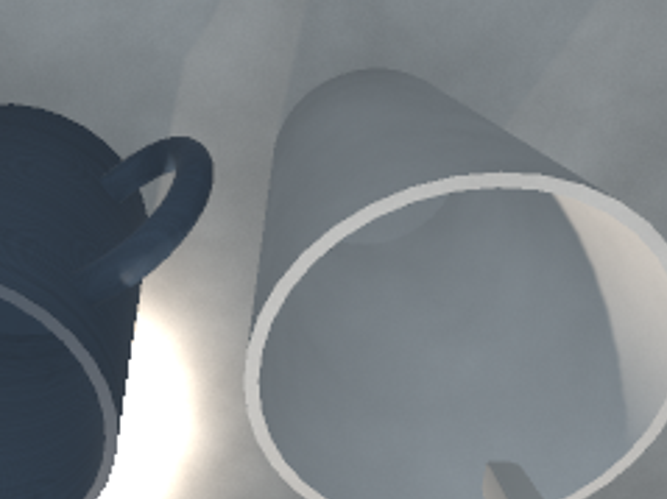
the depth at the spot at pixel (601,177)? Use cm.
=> 28.5
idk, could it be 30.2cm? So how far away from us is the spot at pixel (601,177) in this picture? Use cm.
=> 28.5
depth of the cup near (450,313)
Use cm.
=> 24.6
